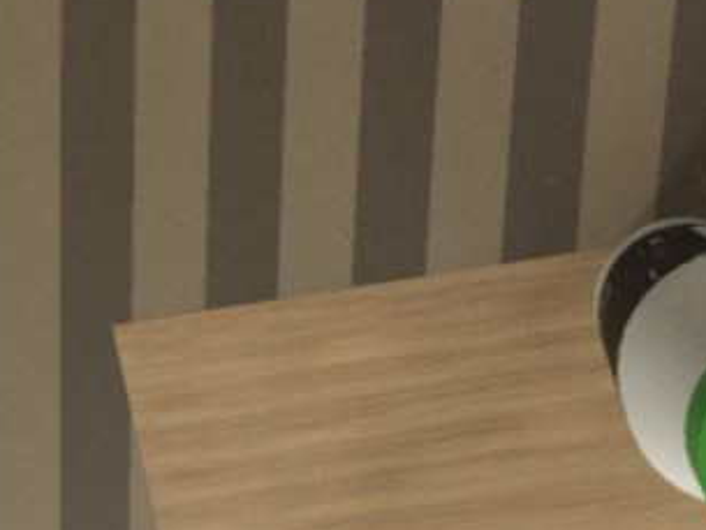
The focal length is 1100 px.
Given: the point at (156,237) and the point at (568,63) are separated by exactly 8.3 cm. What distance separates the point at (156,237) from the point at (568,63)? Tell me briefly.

The answer is 8.3 cm.

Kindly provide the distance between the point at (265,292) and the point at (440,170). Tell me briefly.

4.1 cm

